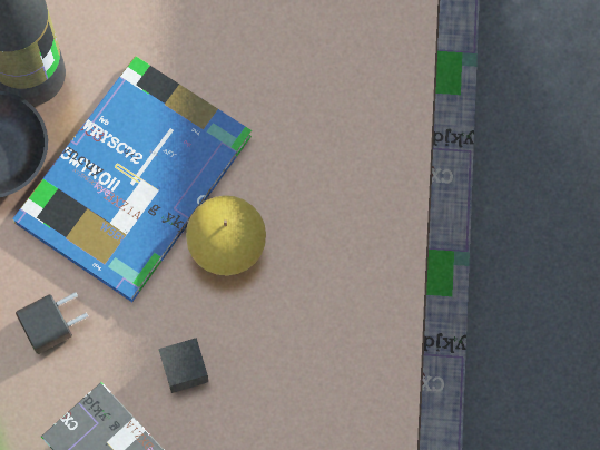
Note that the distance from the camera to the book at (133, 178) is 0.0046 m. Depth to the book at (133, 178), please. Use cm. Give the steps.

0.0046 m can't be right, so I'll go by the picture.
Actual size ≈ 11.7 cm
Opposite edges: (76, 136), (190, 218)
Size in pixels = sqrt((190 - 76)^2 + (218 - 136)^2) = 140 px
Focal length ≈ 1490 px
Distance from the camera = focal length * actual size / size in pixels = 1490 * 11.7 / 140 = 124.5 cm
